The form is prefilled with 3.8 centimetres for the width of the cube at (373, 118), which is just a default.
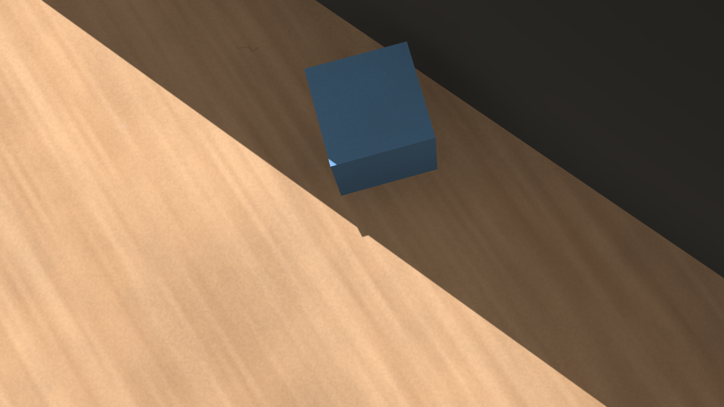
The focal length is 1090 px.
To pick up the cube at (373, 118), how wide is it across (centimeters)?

approximately 2.7 centimetres

